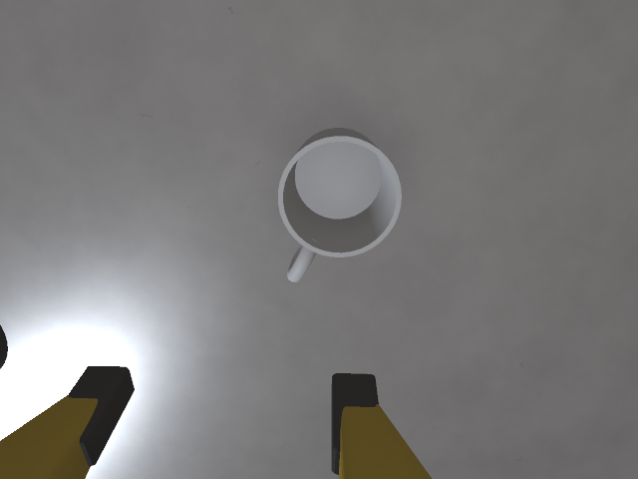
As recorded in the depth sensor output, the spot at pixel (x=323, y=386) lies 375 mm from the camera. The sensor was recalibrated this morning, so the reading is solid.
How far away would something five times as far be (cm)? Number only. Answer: 187.5
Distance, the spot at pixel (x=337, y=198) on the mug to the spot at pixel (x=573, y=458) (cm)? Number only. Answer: 33.6
